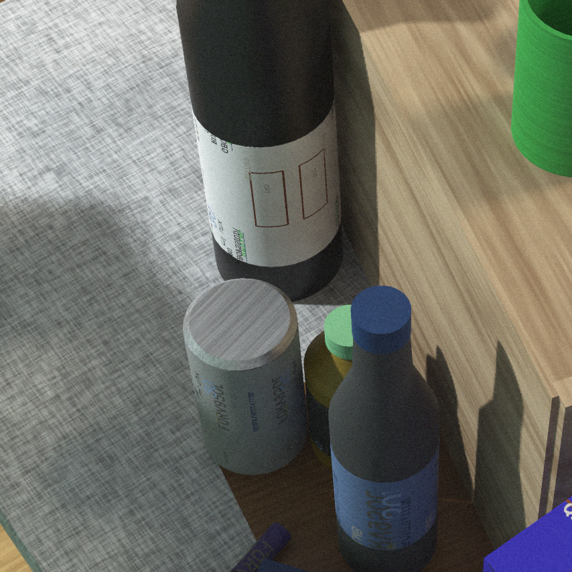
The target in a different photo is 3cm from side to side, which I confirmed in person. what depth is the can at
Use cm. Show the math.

True span ~ 6.4 cm
Endpoints: (193, 383), (302, 369)
Apparent span = sqrt((302 - 193)**2 + (383 - 369)**2) = 110 px
Focal length ~ 1630 px
Depth = focal length * true span / apparent span = 1630 * 6.4 / 110 = 94.8 cm
